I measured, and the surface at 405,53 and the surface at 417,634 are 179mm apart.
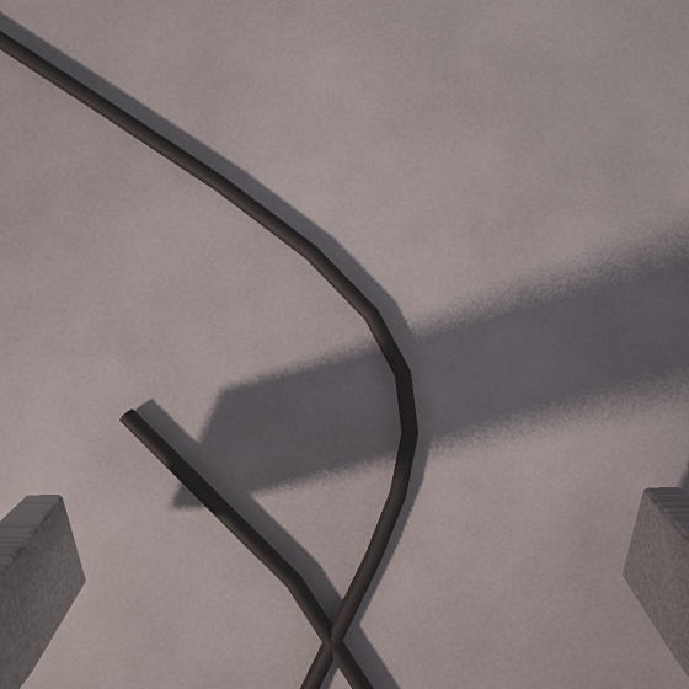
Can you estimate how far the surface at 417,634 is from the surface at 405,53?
Based on your figure, 179mm.

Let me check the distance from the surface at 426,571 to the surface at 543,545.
36mm

